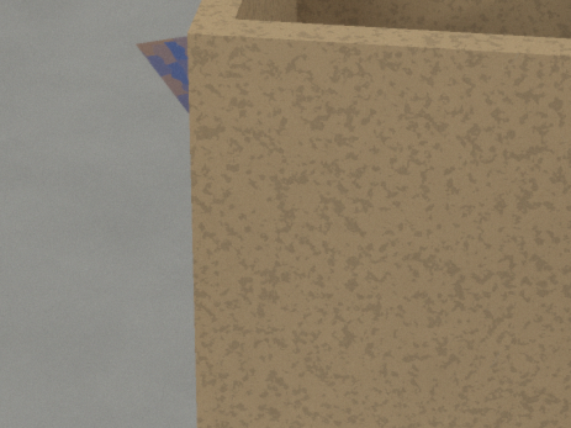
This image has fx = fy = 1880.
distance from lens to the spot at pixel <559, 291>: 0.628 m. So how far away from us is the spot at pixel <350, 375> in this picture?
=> 0.656 m
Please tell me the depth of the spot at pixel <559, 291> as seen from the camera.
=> 0.628 m
